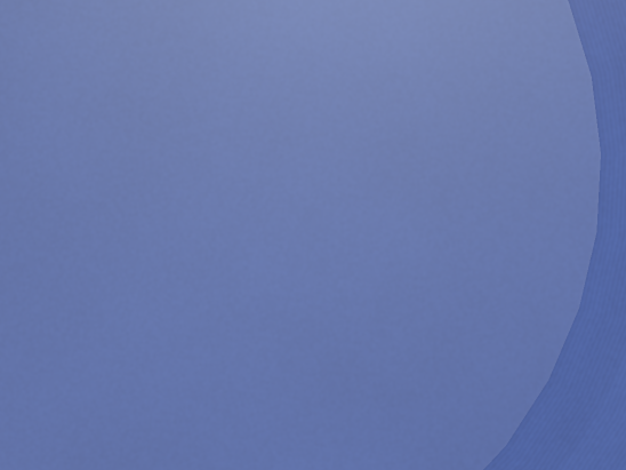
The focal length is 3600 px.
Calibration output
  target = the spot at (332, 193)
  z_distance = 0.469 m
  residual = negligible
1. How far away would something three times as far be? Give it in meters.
1.407 m
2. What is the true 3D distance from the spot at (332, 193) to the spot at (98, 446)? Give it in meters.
approximately 0.045 m
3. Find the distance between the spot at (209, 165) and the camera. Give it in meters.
approximately 0.469 m
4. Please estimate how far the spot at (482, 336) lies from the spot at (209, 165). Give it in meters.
approximately 0.042 m
